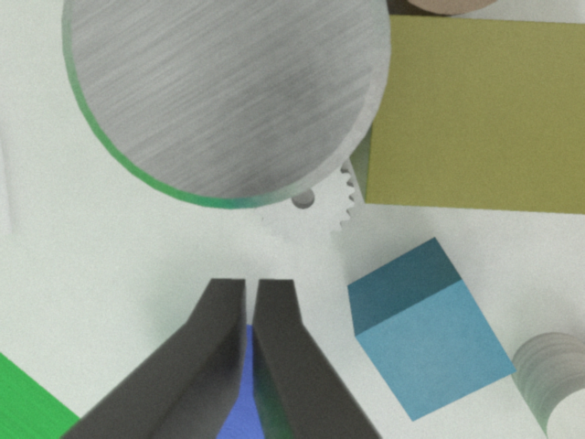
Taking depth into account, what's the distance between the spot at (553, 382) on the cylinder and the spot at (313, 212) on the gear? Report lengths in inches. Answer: 5 inches.
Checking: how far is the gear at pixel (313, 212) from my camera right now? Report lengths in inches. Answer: 9.2 inches.
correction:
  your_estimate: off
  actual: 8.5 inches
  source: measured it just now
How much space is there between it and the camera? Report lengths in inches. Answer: 8.5 inches.
